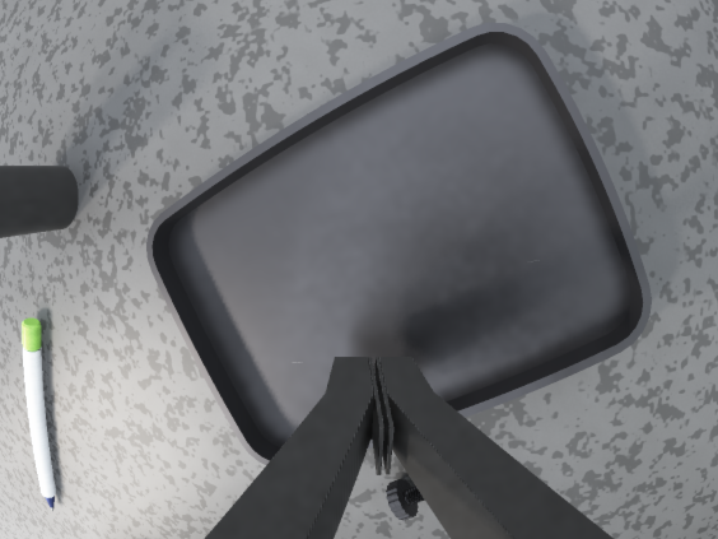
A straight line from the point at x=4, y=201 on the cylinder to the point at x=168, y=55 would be 8 centimeters long.
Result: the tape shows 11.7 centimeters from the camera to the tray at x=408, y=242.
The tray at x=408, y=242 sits 11.7 centimeters from the camera.
